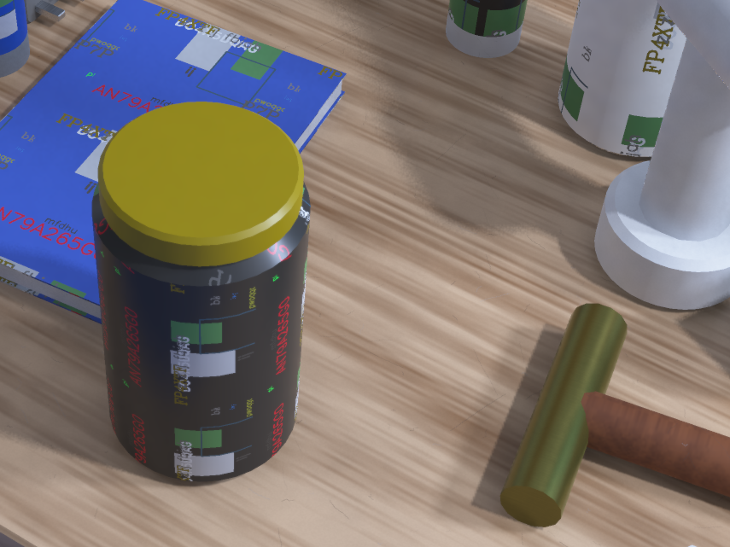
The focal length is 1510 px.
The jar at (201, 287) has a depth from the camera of 54.4 centimeters.
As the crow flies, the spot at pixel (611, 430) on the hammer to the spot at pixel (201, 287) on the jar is 20.7 centimeters.
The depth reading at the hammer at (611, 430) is 65.1 centimeters.
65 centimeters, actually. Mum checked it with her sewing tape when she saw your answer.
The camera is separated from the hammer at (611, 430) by 65 centimeters.
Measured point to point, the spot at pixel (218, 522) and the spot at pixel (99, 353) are 10.6 centimeters apart.
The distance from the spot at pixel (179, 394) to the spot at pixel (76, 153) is 20.5 centimeters.
